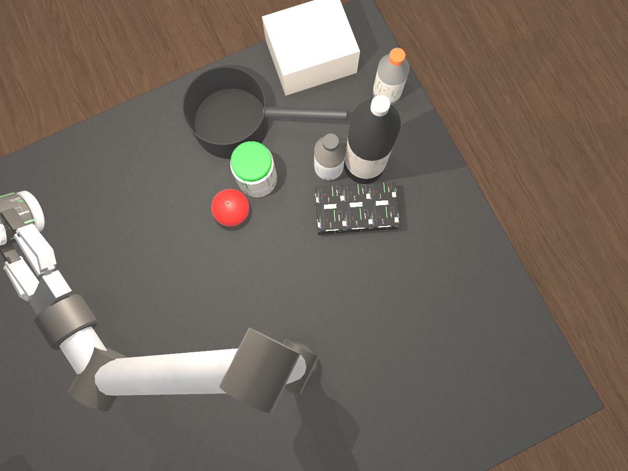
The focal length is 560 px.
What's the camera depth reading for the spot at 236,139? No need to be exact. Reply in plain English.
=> 121 cm or so.
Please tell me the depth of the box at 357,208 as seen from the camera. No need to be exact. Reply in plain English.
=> Roughly 114 cm.
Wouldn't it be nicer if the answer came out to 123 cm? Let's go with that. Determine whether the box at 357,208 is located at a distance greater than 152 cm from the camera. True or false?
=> false
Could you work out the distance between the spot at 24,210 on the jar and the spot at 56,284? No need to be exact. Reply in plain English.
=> It's about 13 cm.
